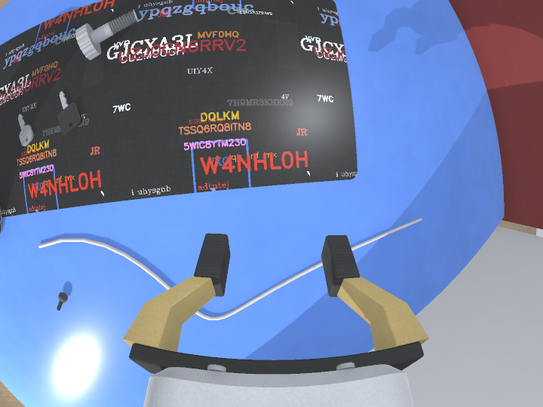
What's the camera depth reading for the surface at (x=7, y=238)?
15.1 centimetres
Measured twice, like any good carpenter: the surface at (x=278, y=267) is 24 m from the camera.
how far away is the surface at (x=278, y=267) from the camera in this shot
About 24 centimetres, going by the photo. Is 24 m a typo?
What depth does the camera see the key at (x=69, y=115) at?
15.9 centimetres
